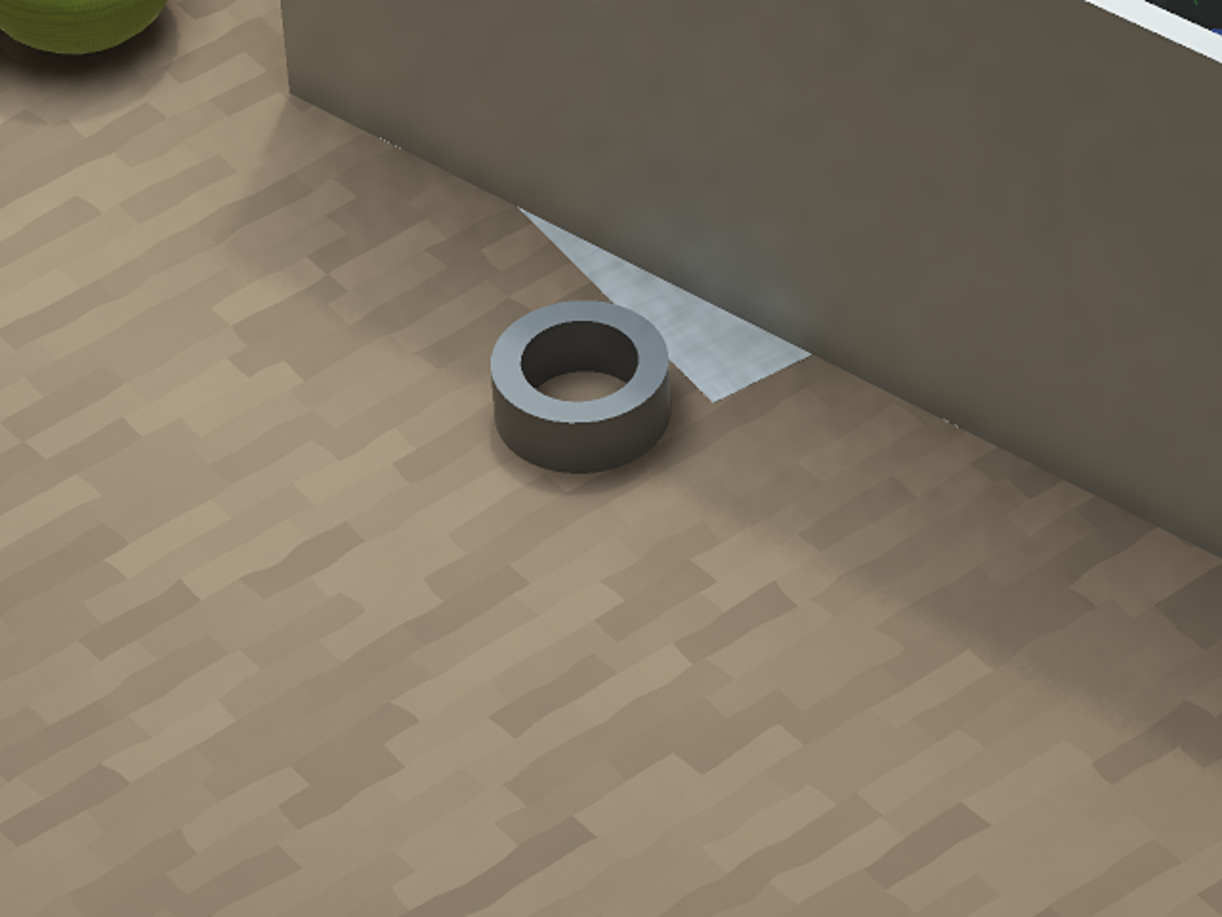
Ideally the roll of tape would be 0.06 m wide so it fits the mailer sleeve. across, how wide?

About 0.05 m.

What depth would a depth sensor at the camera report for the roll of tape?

About 1.67 m.

